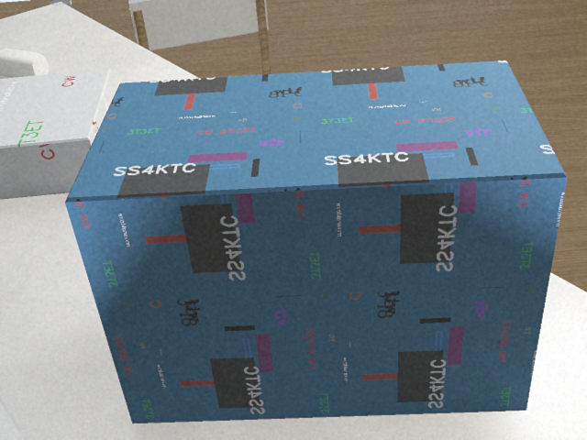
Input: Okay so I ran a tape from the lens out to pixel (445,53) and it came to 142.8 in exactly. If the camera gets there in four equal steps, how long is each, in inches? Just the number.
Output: 35.7
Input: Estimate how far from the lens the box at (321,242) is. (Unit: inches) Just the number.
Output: 7
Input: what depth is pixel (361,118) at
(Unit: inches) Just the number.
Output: 7.6
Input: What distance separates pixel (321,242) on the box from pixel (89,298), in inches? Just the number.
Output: 4.8
